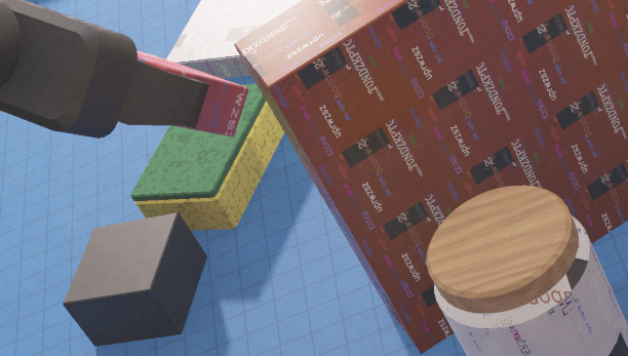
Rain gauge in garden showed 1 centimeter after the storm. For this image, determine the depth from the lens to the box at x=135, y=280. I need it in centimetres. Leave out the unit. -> 96.9
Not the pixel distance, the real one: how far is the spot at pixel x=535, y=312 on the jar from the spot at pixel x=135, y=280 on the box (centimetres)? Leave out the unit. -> 31.7
